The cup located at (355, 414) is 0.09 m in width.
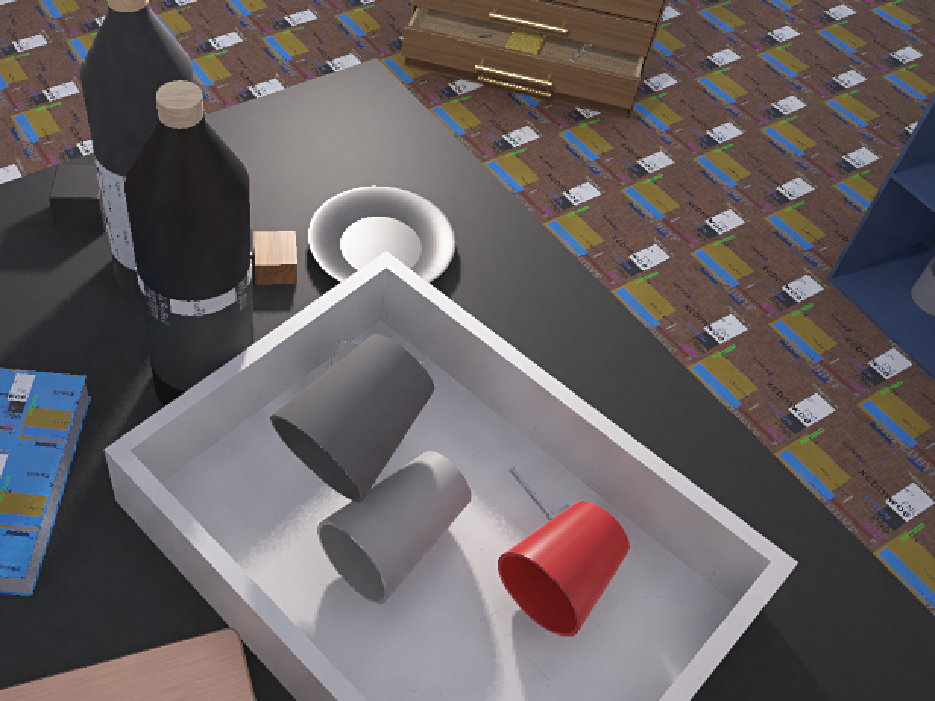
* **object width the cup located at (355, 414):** 0.09 m
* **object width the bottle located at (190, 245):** 0.099 m
